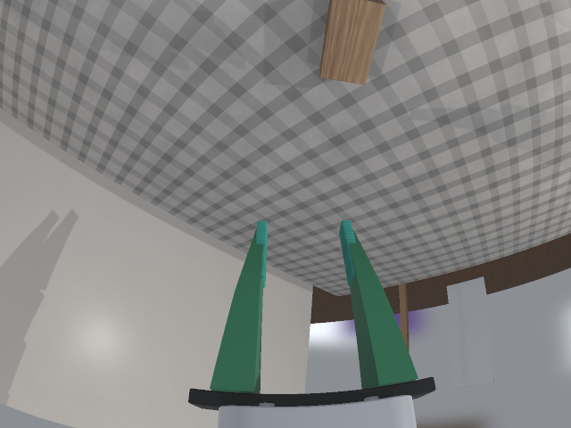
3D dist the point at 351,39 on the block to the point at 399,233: 13.8 inches.
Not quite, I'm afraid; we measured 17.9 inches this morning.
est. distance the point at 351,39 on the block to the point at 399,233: 17.9 inches.
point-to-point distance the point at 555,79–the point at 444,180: 10.2 inches.
